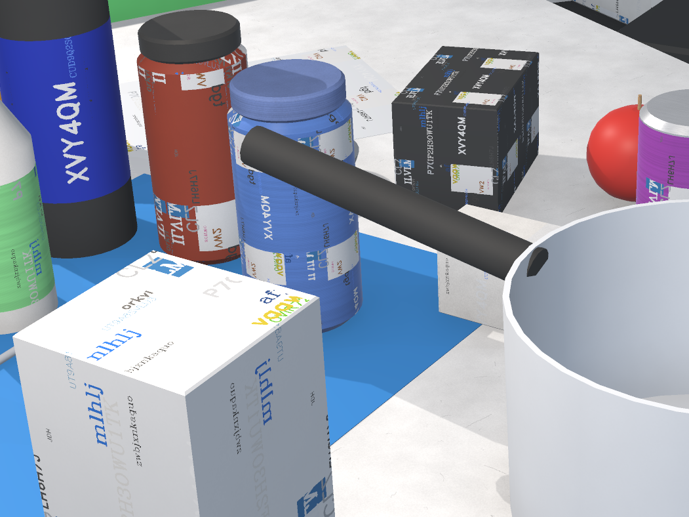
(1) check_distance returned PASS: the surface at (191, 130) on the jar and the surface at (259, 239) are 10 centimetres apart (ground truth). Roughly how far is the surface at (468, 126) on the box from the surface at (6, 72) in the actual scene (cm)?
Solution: 28.2 centimeters
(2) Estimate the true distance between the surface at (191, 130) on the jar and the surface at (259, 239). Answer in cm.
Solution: 10 centimeters
